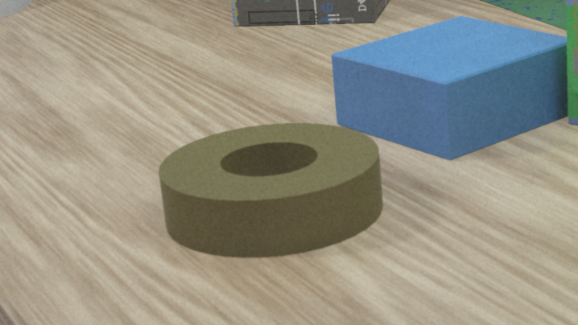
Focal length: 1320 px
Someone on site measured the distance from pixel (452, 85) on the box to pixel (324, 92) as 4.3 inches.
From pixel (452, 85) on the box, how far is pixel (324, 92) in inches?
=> 4.3 inches
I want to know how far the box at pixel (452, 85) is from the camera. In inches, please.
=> 18.3 inches
